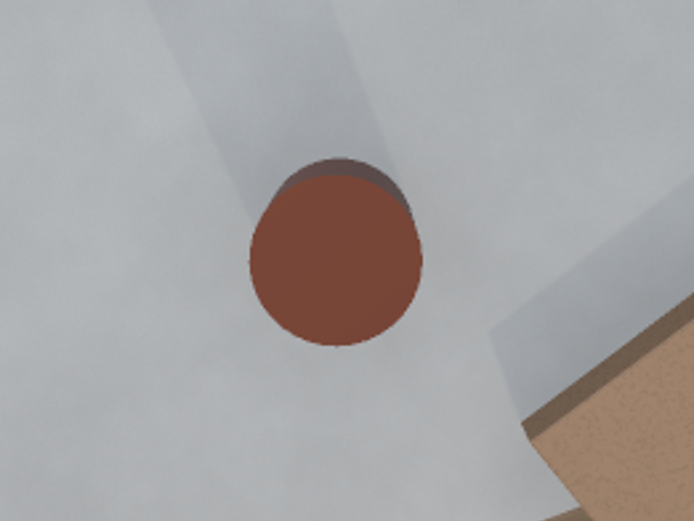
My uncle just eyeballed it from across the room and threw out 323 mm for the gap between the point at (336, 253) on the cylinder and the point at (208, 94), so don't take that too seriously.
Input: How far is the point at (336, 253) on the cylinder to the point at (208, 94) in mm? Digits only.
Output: 81
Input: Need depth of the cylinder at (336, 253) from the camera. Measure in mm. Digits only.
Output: 362
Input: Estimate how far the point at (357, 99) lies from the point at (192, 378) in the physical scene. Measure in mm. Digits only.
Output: 105
